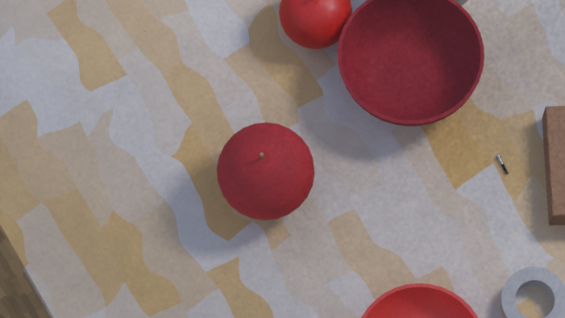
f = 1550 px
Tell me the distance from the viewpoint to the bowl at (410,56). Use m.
Close to 1.33 metres.
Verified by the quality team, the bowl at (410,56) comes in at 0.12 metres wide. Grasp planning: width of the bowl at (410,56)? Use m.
That's given as 0.12 metres.
